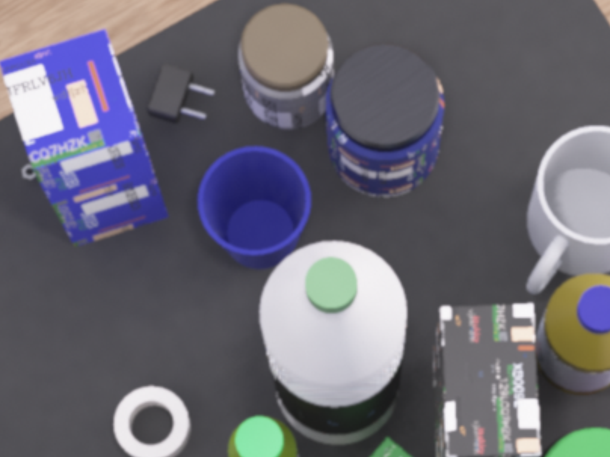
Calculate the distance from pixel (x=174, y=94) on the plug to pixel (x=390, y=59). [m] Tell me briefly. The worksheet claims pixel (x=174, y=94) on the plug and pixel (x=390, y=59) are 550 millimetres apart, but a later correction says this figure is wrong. Close to 0.19 m.
